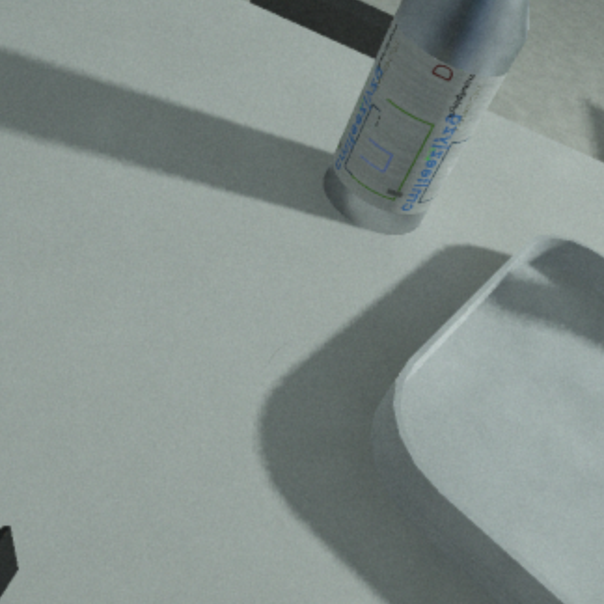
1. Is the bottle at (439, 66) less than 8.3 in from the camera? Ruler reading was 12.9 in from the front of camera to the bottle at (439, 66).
no
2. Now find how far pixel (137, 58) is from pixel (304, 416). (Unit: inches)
10.5 in
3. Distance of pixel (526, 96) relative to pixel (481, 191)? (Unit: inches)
103.6 in
